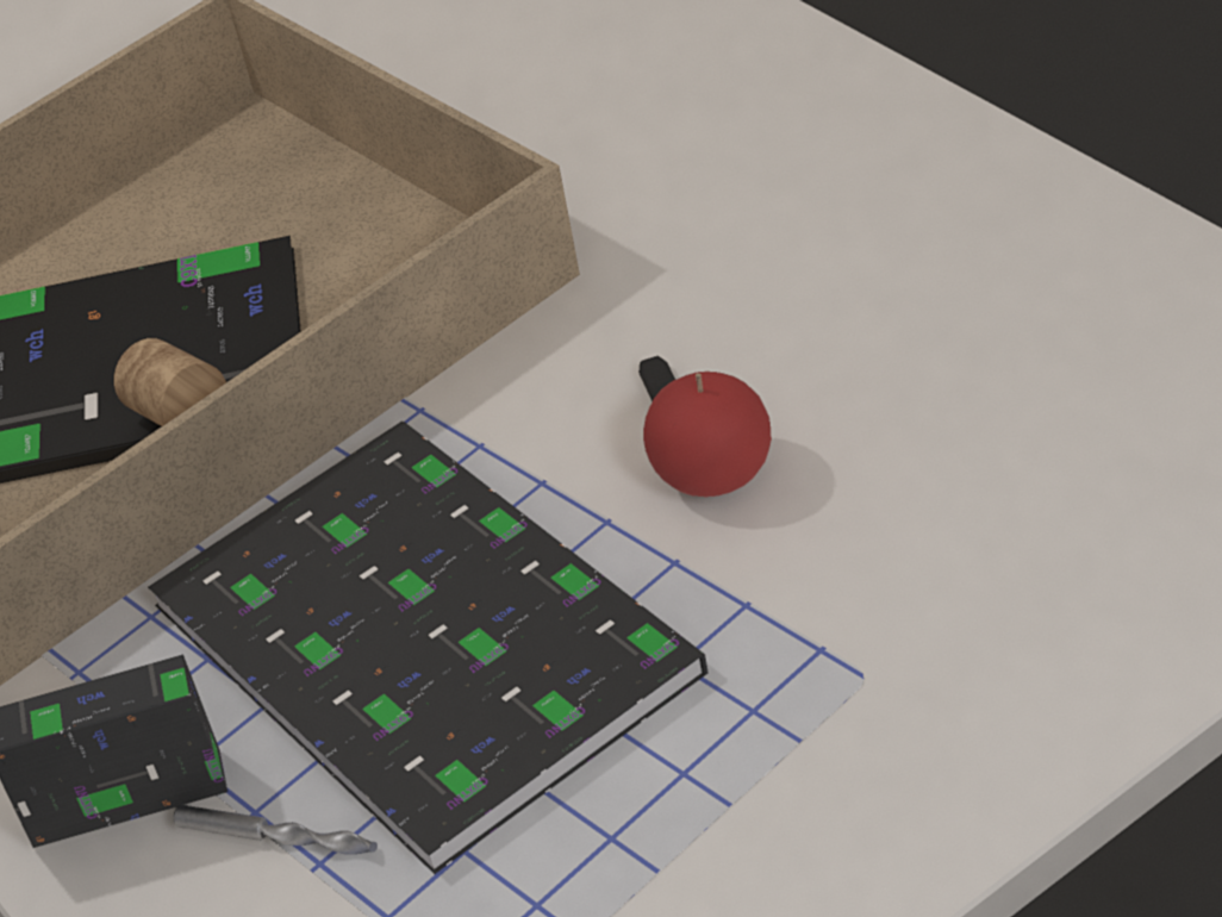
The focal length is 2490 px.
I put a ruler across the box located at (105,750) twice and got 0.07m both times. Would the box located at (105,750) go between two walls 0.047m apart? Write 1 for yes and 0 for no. 0
